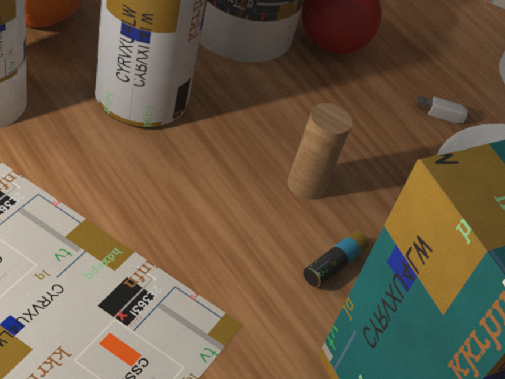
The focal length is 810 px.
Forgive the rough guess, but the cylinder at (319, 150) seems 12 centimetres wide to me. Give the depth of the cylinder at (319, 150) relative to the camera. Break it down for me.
Actual size ≈ 2.6 cm
Endpoints: (300, 145), (338, 158)
Size in the image = √((338 − 300)² + (158 − 145)²) = 40 px
Depth = focal length × actual size ÷ size in the image = 810 × 2.6 ÷ 40 = 52.6 cm
